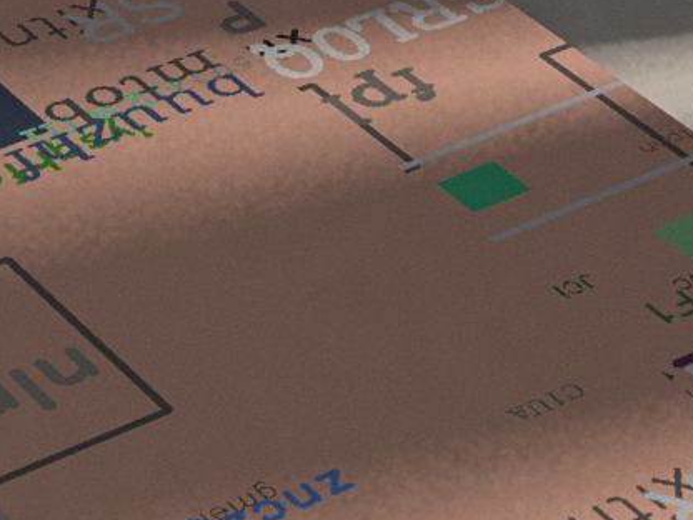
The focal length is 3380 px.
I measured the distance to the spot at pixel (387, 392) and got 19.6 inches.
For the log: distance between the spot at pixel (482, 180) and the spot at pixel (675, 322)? around 1.9 inches
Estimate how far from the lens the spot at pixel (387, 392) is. 19.6 inches
